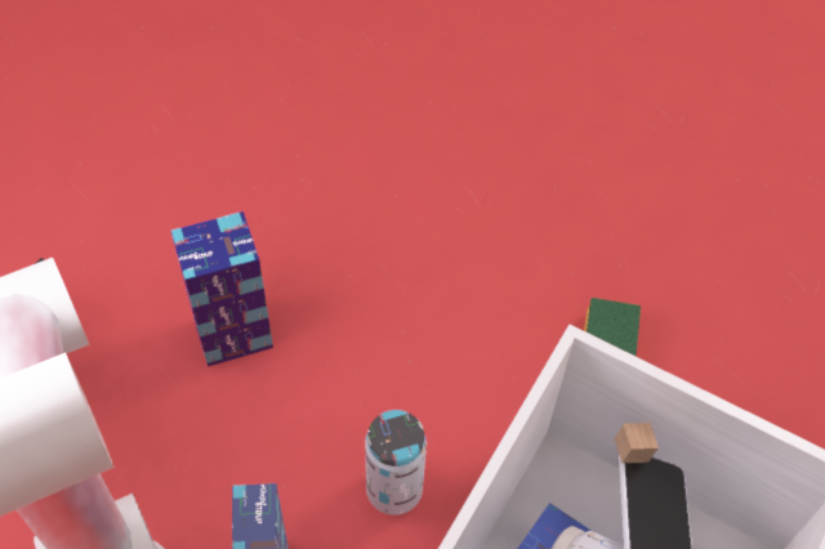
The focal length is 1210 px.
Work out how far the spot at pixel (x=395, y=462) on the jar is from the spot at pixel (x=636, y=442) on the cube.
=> 23.3 cm
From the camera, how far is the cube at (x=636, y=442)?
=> 116.2 cm
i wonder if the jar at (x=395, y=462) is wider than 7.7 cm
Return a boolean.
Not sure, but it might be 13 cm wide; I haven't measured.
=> False
